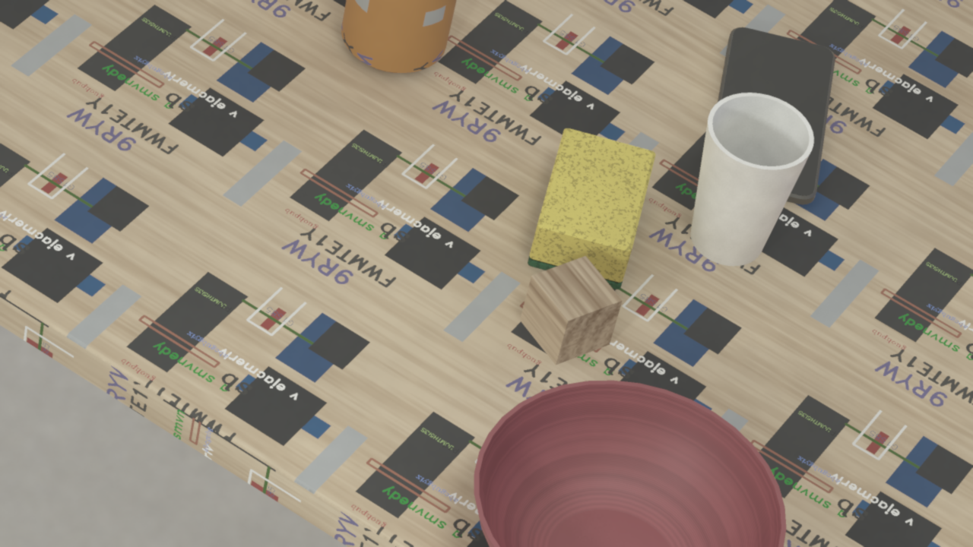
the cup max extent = 0.11 metres
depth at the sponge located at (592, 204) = 2.29 metres
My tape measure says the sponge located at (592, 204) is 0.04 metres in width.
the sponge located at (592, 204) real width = 0.04 metres
